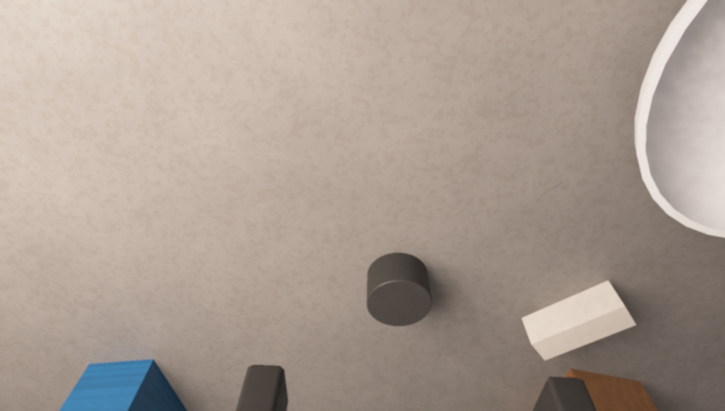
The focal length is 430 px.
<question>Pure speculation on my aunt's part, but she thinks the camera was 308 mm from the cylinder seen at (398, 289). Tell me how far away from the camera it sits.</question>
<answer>224 mm</answer>
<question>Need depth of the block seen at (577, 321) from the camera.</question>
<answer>242 mm</answer>
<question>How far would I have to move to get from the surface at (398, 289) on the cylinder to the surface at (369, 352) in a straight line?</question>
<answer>86 mm</answer>
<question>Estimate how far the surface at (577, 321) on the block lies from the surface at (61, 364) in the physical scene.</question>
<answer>345 mm</answer>
